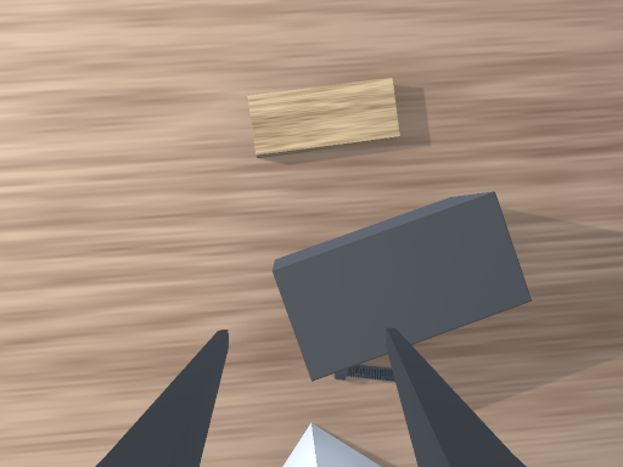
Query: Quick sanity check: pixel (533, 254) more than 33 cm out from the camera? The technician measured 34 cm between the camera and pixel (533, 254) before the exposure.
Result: Yes
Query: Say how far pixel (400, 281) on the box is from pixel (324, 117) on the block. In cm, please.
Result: 11
